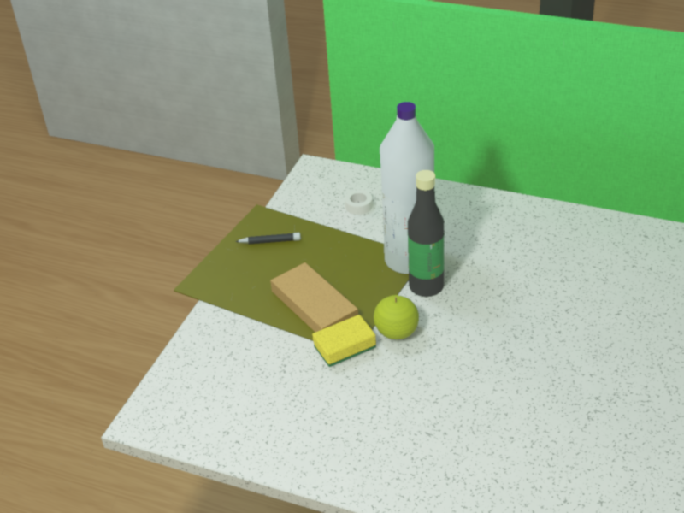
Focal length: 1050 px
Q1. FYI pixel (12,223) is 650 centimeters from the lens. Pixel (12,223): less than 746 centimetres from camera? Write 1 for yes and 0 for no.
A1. 1

